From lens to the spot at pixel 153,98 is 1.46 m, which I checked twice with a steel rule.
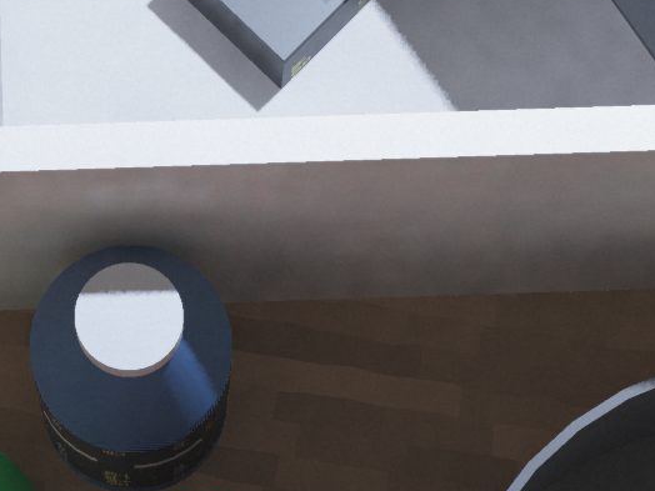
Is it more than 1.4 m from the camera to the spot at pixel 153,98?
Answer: yes
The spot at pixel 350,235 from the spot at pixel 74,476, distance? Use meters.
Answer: It comes to 0.17 m.
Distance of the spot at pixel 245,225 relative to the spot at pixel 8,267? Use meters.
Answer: I get 0.1 m.
